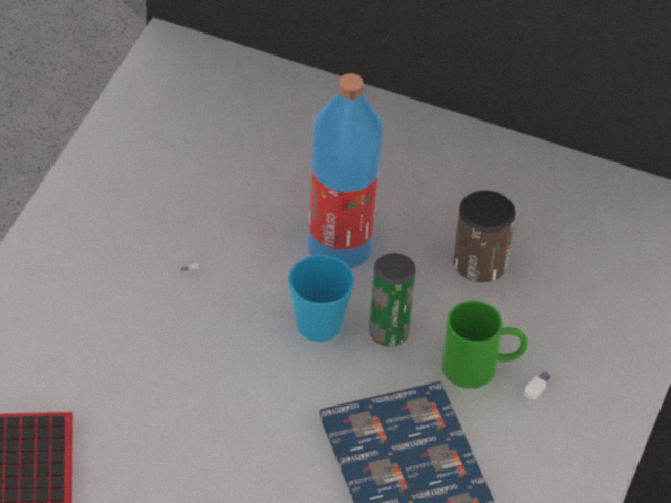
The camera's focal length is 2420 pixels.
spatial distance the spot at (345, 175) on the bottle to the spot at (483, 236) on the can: 0.21 meters
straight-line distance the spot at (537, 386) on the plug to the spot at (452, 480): 0.19 meters
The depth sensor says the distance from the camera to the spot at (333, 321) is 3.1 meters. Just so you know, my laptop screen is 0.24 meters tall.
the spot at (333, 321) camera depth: 3.1 meters
